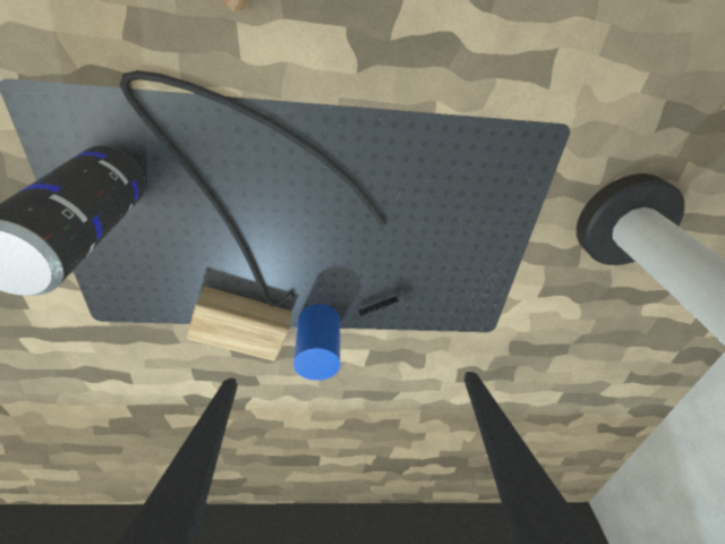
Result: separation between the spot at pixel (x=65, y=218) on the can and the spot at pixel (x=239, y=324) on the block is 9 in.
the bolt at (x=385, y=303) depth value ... 20 in.
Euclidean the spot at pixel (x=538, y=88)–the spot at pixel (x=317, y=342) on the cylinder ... 14 in.
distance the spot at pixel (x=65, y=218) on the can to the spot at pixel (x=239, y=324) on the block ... 9 in.
